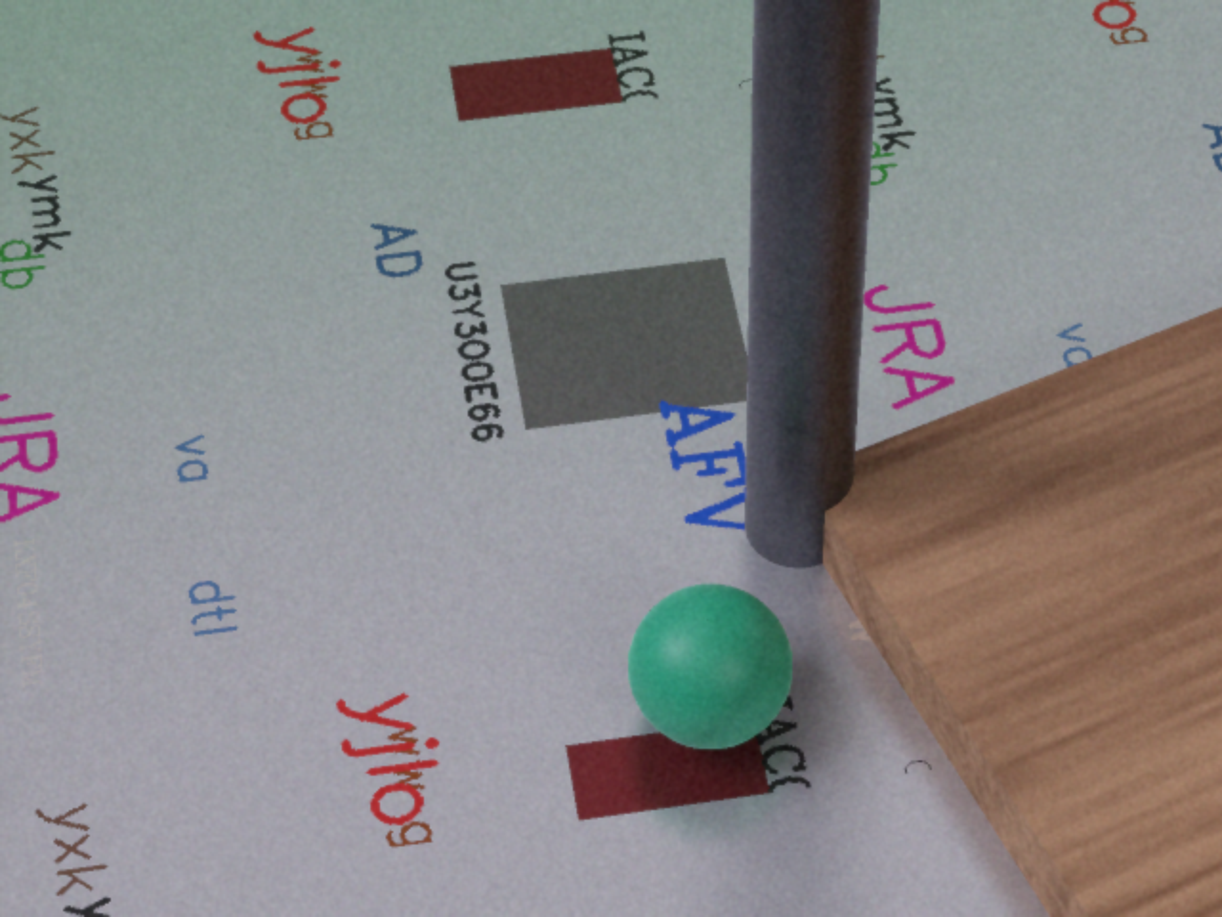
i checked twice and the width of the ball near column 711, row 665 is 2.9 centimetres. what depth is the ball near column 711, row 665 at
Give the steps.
Physical size ≈ 2.9 cm, as given
Edge pixels: (629, 666), (791, 666)
Apparent size = 791 - 629 = 162 px
Focal length ≈ 3500 px
Depth = focal length * physical size / apparent size = 3500 * 2.9 / 162 = 62.7 cm
